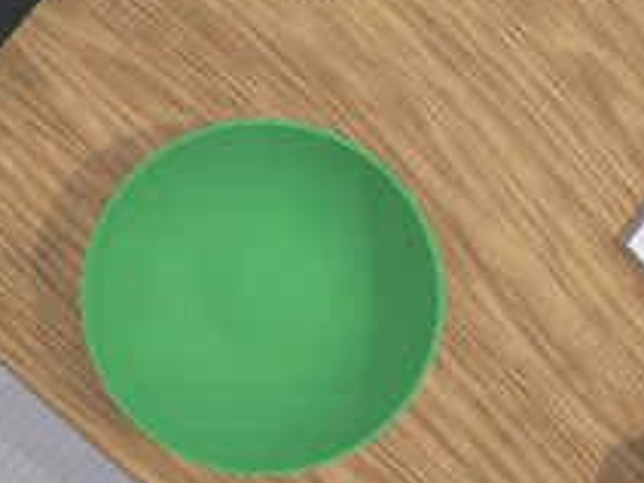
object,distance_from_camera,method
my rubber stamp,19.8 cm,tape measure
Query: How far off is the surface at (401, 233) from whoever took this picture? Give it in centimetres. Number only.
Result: 34
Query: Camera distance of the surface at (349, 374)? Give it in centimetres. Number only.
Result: 36.1
